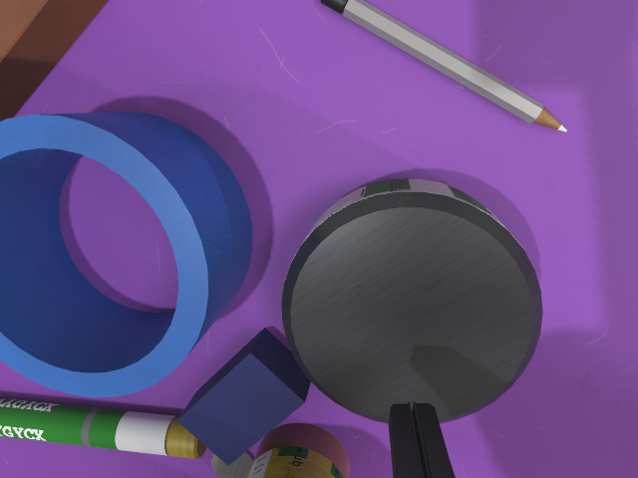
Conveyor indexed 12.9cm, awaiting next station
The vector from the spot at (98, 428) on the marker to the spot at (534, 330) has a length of 18.8cm.
